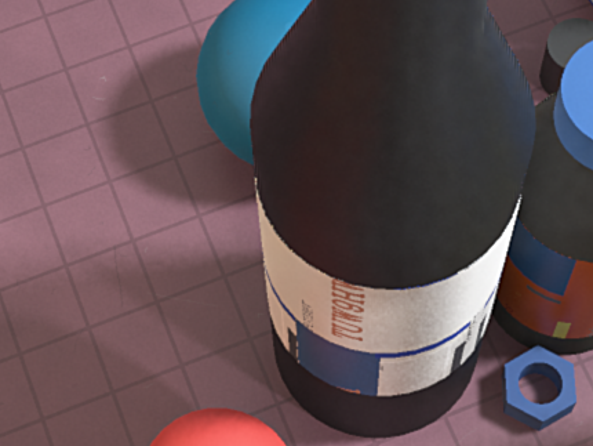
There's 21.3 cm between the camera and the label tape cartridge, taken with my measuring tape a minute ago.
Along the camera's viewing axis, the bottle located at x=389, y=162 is 29.4 cm out.
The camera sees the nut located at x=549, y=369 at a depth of 43.7 cm.
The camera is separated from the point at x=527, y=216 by 38.1 cm.
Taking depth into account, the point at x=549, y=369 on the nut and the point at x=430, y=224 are 14.4 cm apart.
